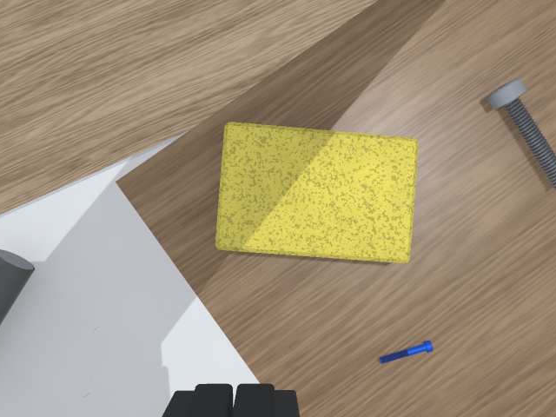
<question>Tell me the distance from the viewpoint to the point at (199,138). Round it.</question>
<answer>~31 cm</answer>
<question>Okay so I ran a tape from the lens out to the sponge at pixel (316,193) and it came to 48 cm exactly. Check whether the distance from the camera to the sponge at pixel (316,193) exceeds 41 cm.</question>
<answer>yes</answer>
